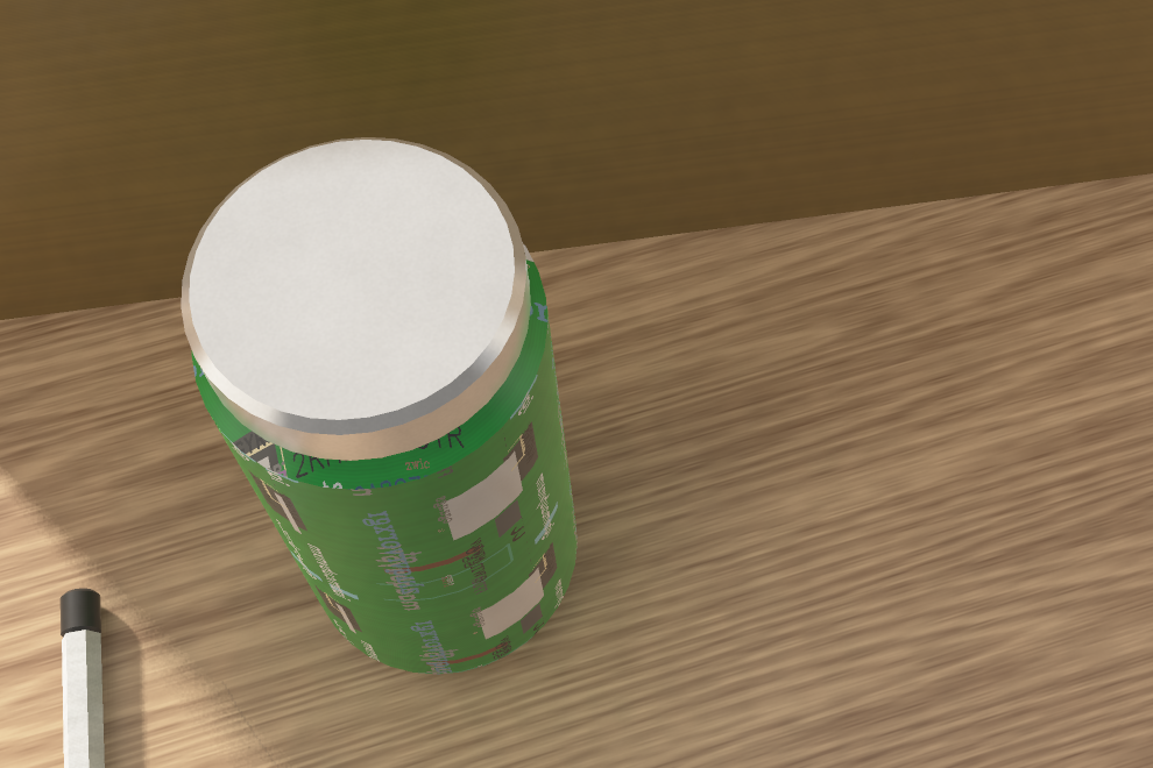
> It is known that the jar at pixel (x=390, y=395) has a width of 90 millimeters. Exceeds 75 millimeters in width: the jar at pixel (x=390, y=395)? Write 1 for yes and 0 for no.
1
